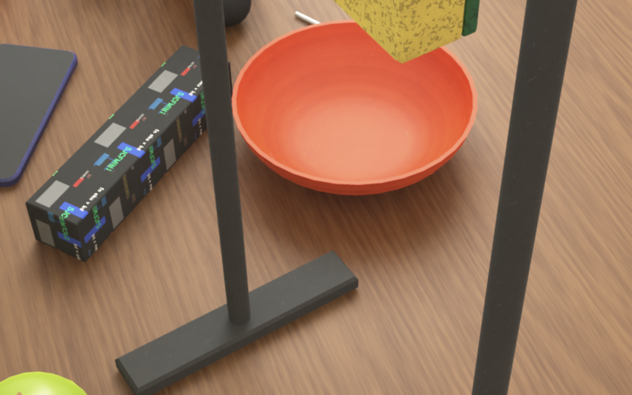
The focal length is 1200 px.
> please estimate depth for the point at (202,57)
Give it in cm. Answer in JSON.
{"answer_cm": 59.1}
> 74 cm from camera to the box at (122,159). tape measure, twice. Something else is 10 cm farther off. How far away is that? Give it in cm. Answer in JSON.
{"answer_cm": 84}
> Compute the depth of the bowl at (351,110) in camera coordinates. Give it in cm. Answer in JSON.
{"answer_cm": 81.4}
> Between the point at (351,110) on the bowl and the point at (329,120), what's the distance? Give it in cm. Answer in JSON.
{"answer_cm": 1.8}
